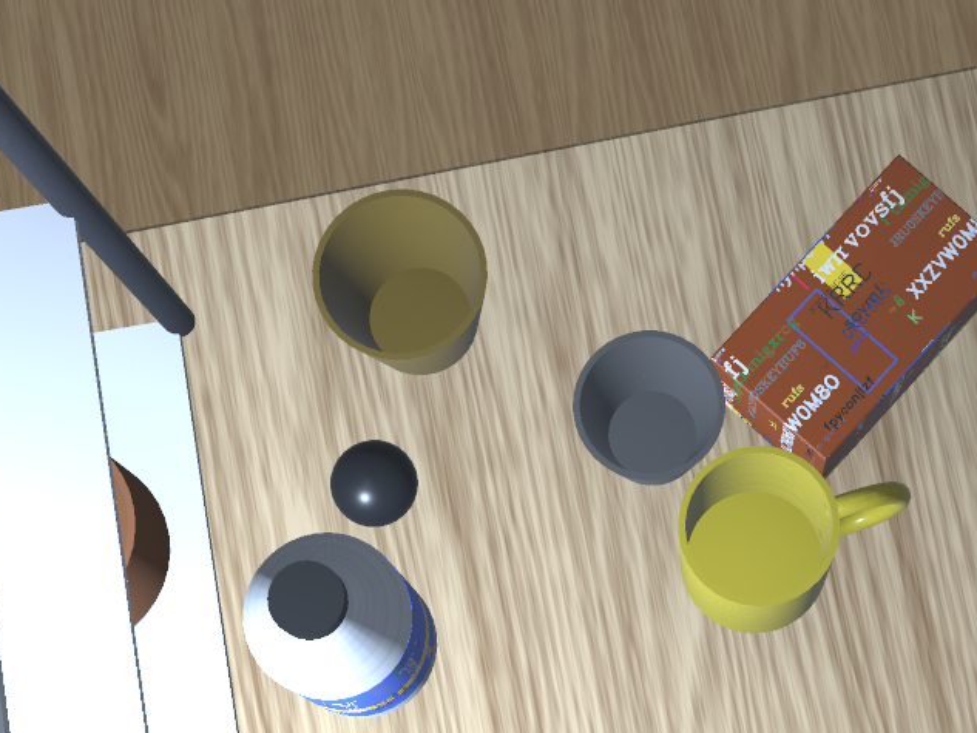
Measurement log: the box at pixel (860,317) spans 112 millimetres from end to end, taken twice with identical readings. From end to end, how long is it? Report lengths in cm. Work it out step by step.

True size = 11.2 cm (given)
Answer: 11.2 cm
